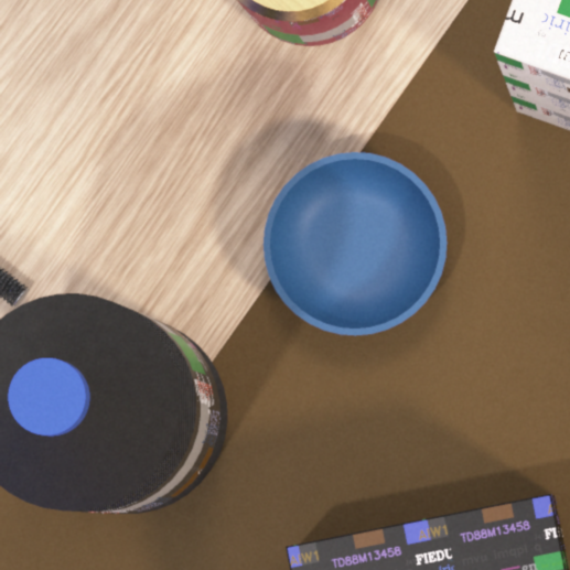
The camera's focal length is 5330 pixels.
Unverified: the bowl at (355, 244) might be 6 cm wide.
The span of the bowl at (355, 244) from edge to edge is 8 cm.
